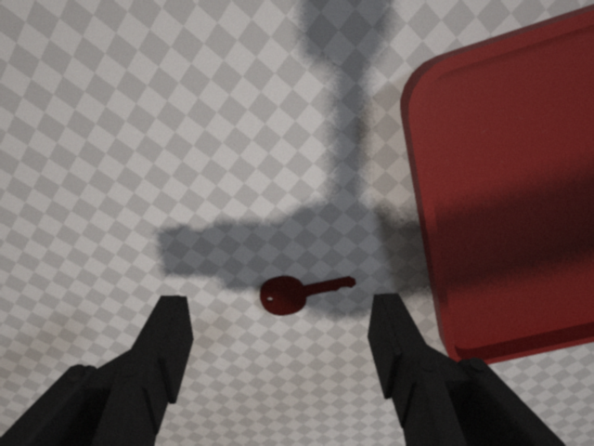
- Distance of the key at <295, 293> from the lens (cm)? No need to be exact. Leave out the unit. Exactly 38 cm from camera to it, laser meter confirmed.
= 38
